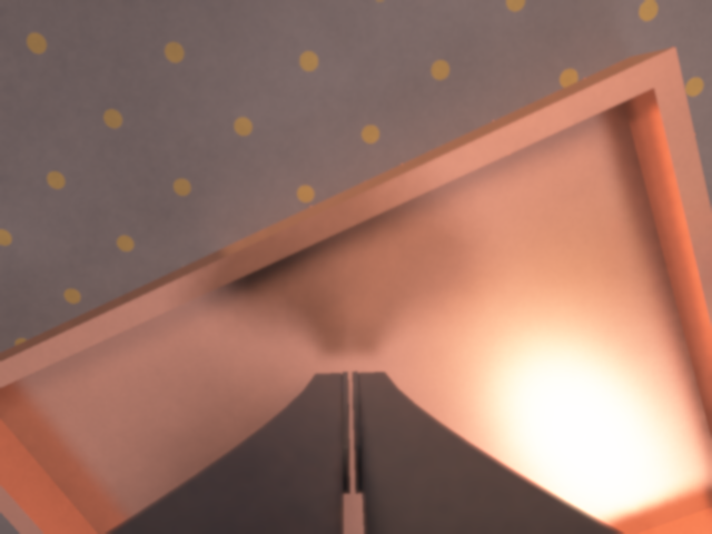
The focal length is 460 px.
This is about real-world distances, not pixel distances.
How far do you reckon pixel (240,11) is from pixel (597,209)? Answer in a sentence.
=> Measured in 3D, the distance from pixel (240,11) to pixel (597,209) is 9.4 cm.
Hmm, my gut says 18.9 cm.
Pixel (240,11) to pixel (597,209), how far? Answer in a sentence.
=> Measured point to point, pixel (240,11) and pixel (597,209) are 9.4 cm apart.
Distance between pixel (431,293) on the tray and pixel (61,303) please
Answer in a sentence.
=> As the crow flies, pixel (431,293) on the tray to pixel (61,303) is 9.5 cm.
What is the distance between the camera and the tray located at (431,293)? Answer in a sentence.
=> The z-distance from the camera to the tray located at (431,293) is 11.7 cm.
